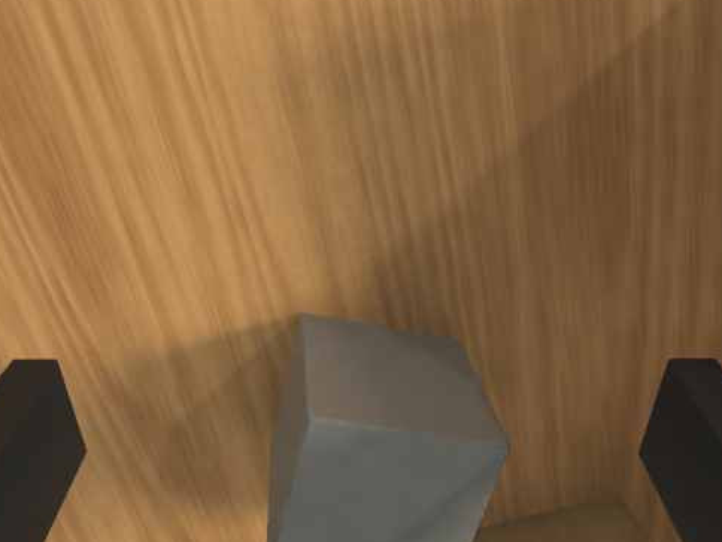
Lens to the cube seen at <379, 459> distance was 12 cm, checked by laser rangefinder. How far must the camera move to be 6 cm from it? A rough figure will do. 6 cm
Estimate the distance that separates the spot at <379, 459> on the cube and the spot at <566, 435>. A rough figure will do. 8 cm
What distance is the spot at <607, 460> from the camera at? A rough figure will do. 18 cm
